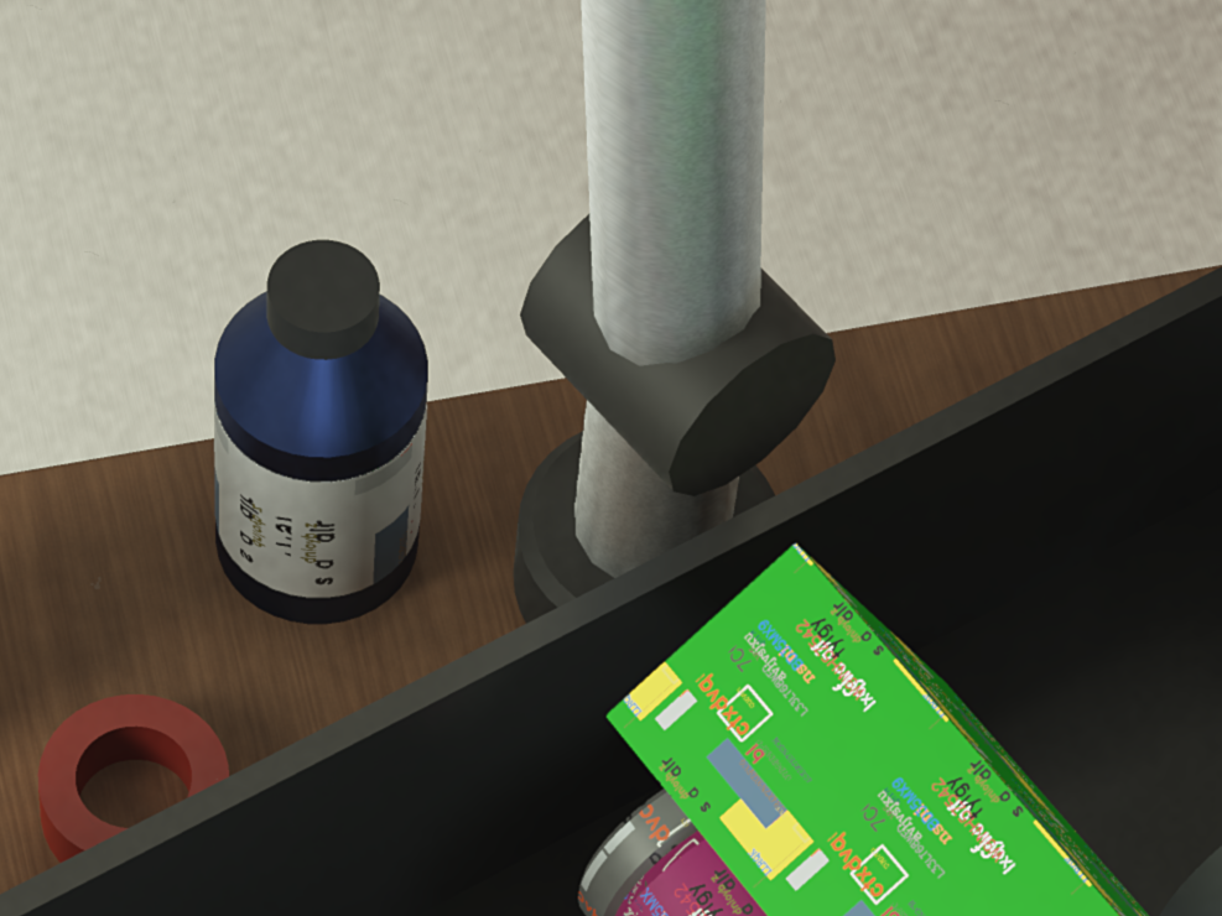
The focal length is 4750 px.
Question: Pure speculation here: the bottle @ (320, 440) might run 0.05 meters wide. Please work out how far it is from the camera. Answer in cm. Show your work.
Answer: Real size: about 5.7 cm
Edge pixels: (214, 432), (425, 432)
Apparent size = 425 - 214 = 211 px
Depth = focal length * real size / apparent size = 4750 * 5.7 / 211 = 128.3 cm
